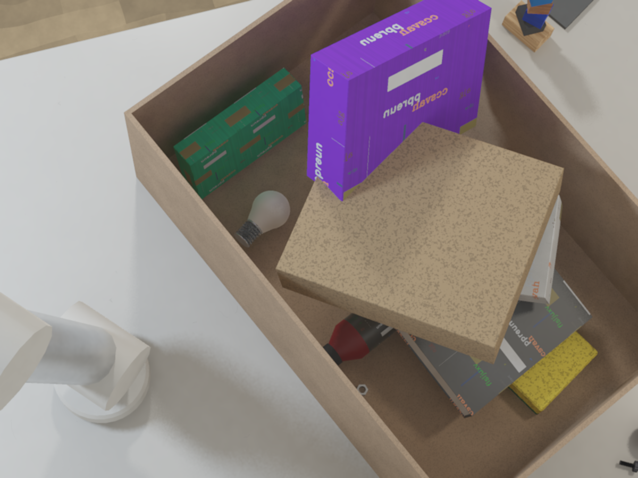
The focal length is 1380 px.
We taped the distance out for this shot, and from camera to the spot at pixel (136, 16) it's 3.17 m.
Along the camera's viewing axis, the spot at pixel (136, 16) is 3.17 m out.
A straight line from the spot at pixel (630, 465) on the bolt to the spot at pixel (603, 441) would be 0.05 m long.
